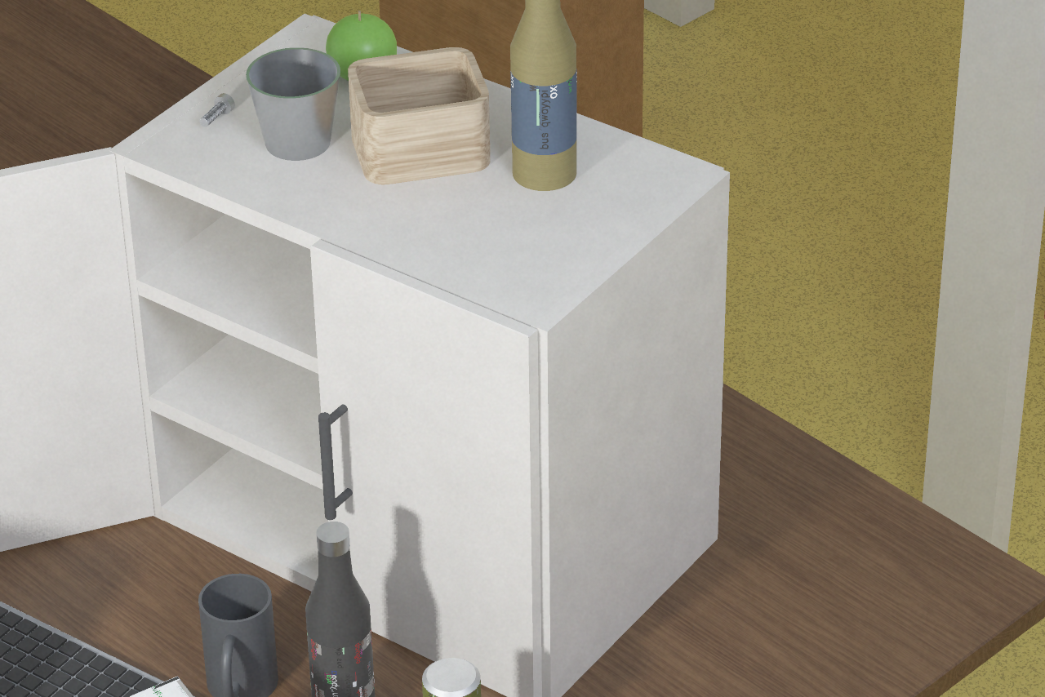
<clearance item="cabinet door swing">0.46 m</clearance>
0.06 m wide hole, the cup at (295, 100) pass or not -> no
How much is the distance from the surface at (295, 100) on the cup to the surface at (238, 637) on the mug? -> Roughly 0.51 m.
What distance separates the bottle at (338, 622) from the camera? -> Around 2.9 m.
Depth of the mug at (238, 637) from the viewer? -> Estimated at 2.96 m.
